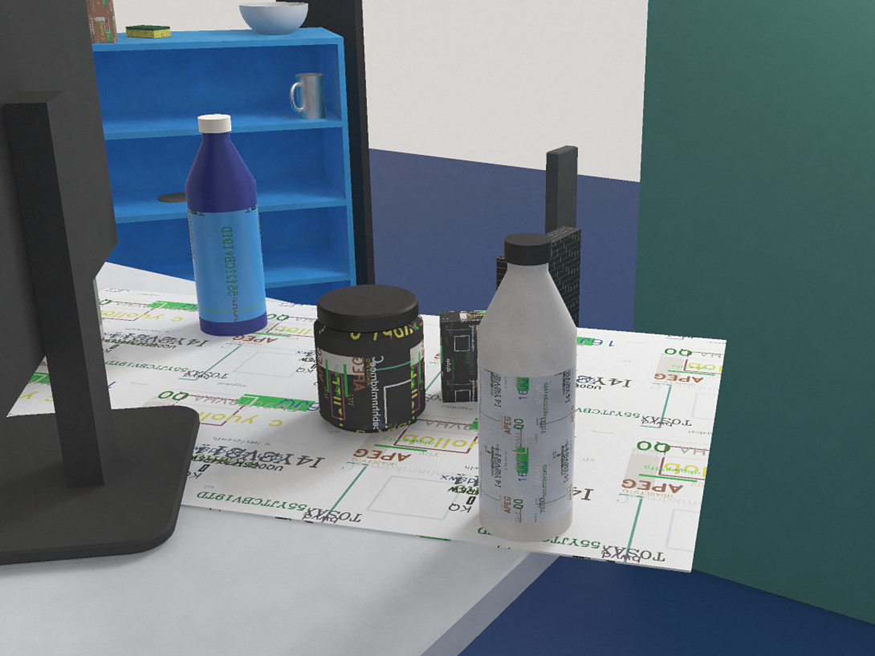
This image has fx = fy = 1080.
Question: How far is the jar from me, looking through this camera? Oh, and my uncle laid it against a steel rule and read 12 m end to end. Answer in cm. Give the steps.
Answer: 12 m can't be right, so I'll go by the picture.
Physical size: about 12.4 cm
Edge pixels: (365, 284), (375, 432)
Size in pixels = sqrt((375 - 365)^2 + (432 - 284)^2) = 148 px
Depth = focal length * physical size / size in pixels = 1080 * 12.4 / 148 = 90.5 cm
